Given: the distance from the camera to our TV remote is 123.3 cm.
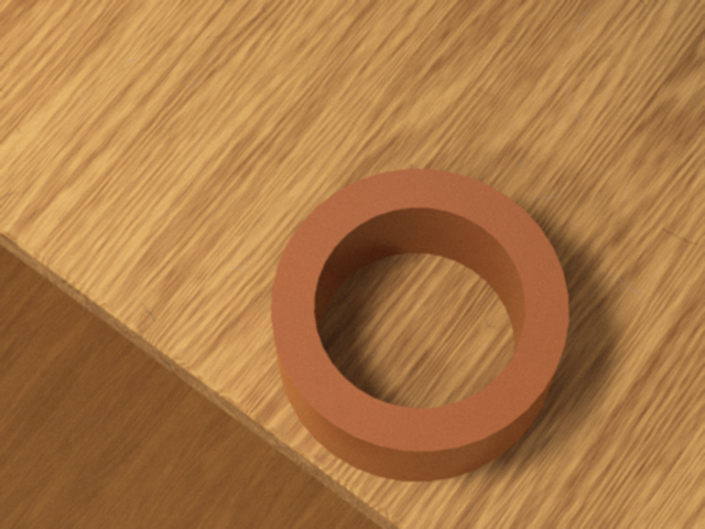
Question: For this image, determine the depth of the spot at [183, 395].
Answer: Approx. 160.2 cm

